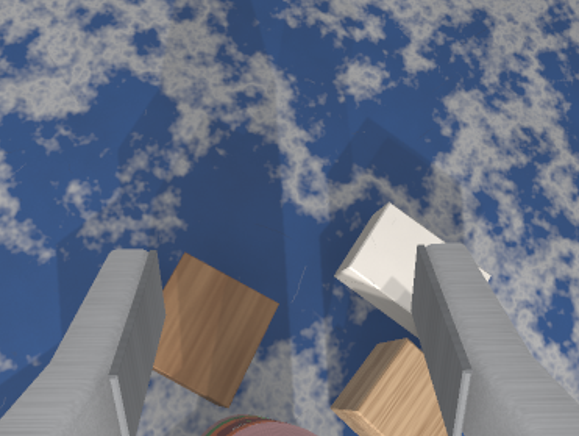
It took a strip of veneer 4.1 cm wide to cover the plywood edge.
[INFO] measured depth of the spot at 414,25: 35.7 cm
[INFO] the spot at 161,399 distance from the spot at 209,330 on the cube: 5.4 cm
